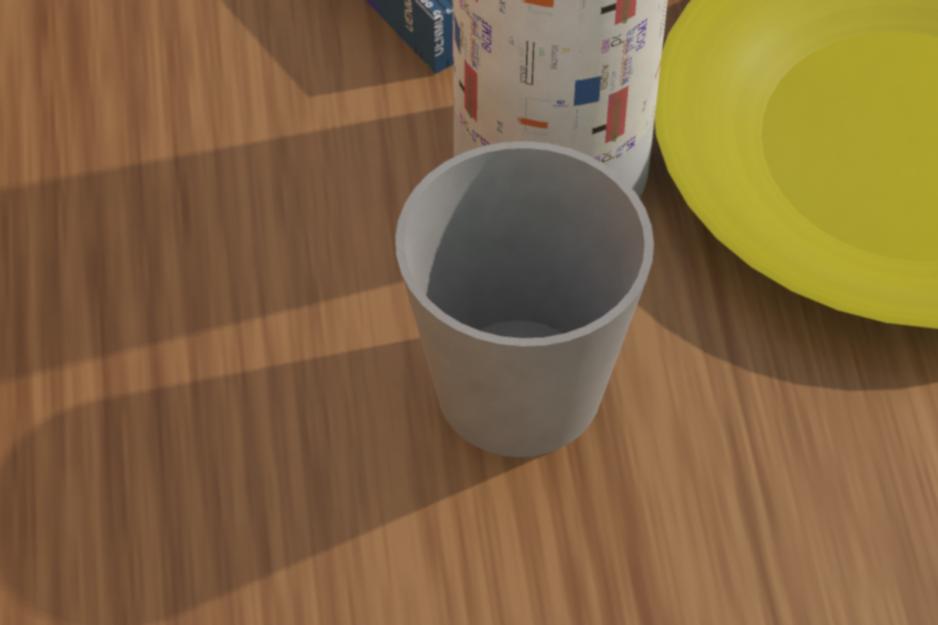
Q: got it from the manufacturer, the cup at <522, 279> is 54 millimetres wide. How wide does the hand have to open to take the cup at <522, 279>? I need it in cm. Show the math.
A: Physical size = 5.4 cm (given)
Answer: 5.4 cm
